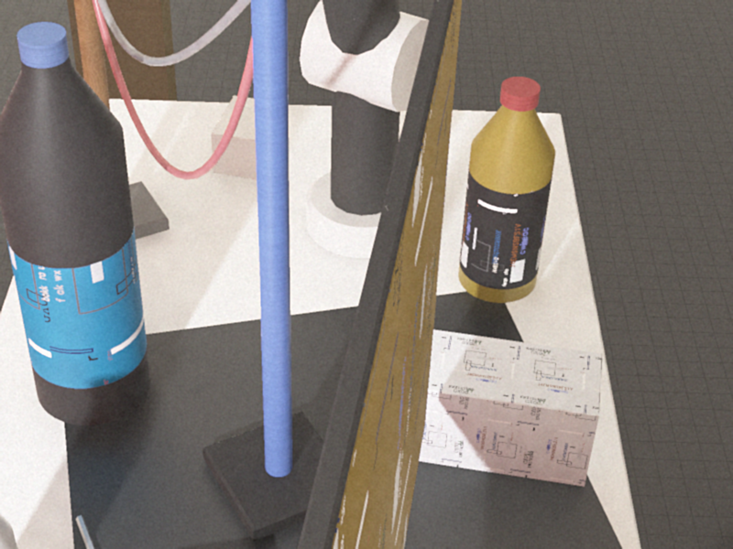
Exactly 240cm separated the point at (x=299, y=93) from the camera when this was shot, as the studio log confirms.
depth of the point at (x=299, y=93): 240cm.
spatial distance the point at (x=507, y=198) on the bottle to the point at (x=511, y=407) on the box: 19.1cm.
